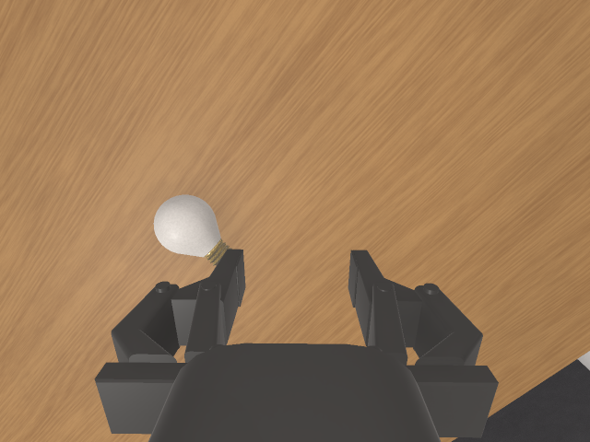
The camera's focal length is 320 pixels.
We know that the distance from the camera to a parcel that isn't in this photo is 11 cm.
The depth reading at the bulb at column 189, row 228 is 13.4 cm.
